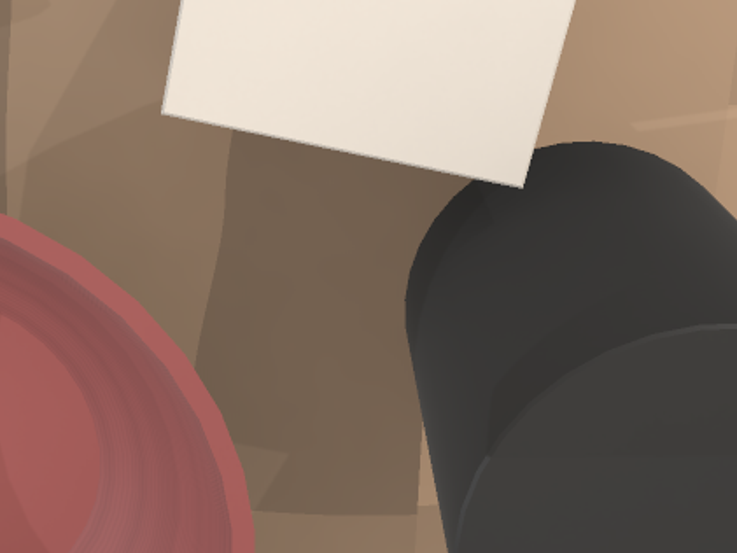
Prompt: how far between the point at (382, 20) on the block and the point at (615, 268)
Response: roughly 0.04 meters

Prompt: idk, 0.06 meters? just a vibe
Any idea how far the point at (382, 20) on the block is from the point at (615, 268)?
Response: I'd say 0.04 meters.

